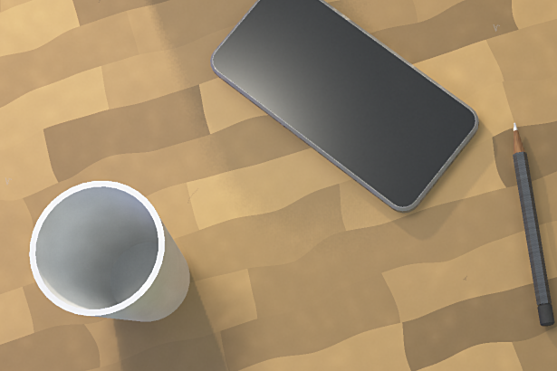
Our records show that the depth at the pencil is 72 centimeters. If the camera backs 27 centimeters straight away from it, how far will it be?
Going by the figure you gave, it's 99 centimeters.
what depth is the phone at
The depth of the phone is 74.7 centimeters.
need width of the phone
Measured across, the phone comes to 7.4 centimeters.
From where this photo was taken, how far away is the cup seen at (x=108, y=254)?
The cup seen at (x=108, y=254) sits 72.5 centimeters from the camera.
